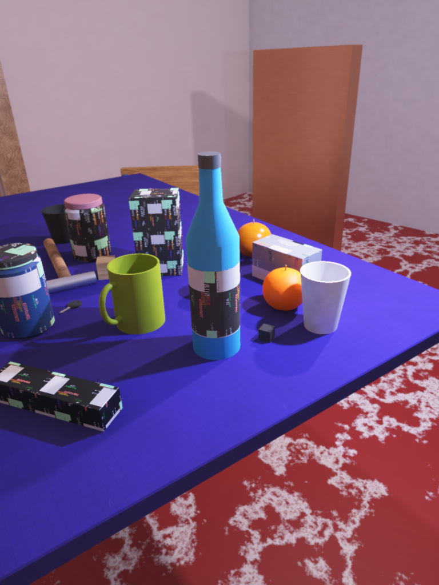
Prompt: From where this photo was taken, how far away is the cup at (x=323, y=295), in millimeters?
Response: 691 mm.

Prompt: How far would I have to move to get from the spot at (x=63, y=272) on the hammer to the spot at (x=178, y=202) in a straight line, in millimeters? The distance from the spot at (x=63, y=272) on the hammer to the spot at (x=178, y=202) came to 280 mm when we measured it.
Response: 280 mm.

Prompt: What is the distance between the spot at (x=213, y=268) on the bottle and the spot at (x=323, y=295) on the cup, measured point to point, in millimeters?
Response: 193 mm.

